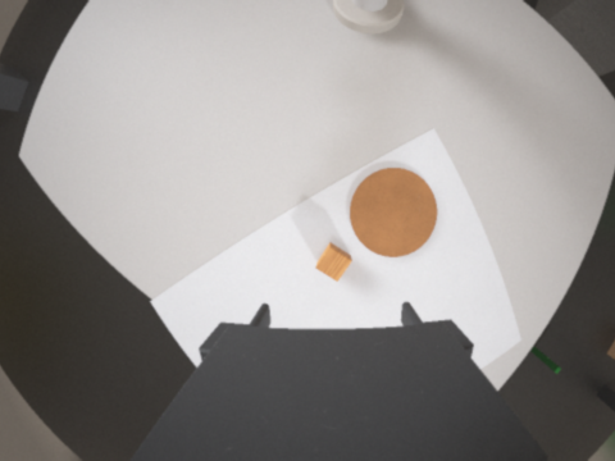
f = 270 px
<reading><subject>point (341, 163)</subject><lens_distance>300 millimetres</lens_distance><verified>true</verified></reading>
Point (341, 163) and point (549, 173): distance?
Roughly 302 millimetres.
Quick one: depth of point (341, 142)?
Roughly 297 millimetres.
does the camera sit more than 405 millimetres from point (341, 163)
No.
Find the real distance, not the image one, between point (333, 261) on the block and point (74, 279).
Roughly 1862 millimetres.
